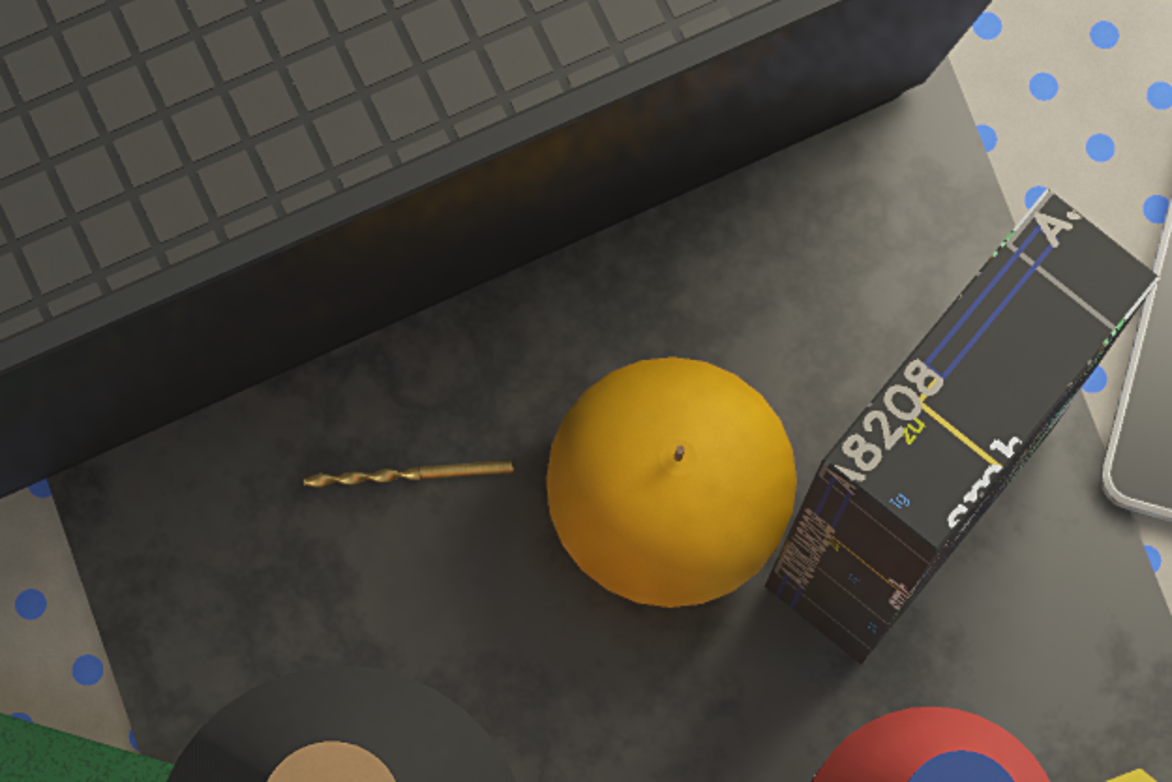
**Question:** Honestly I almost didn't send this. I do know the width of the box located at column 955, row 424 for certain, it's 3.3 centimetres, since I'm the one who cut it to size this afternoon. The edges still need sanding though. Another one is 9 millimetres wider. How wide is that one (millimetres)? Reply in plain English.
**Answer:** Going by the figure you gave, it's 42 millimetres.

